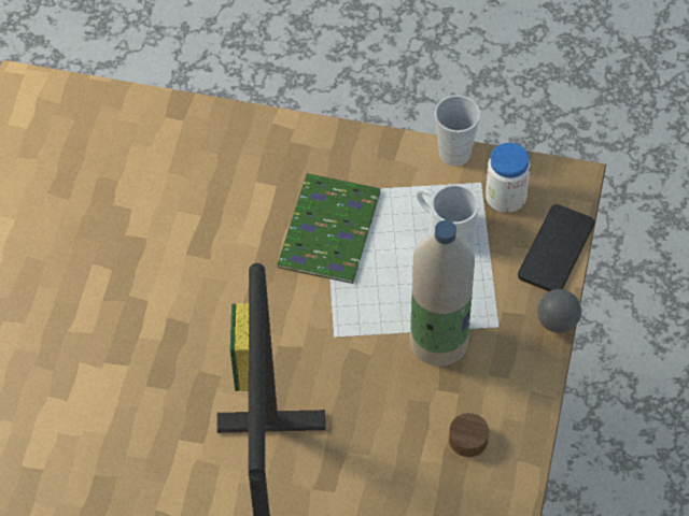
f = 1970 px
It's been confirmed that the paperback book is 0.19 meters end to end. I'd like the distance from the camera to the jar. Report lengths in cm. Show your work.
Actual span ≈ 6.1 cm
Edge pixels: (488, 175), (527, 179)
Span in the image = √((527 - 488)² + (179 - 175)²) = 39 px
Distance = focal length × actual span / span in the image = 1970 × 6.1 / 39 = 308.1 cm
